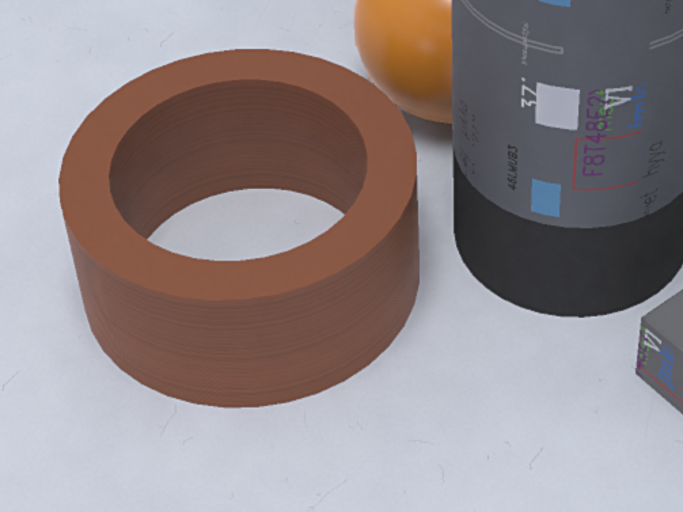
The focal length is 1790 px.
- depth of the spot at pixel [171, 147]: 564 mm
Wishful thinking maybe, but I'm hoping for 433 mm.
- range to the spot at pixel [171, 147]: 564 mm
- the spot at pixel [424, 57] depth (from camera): 565 mm
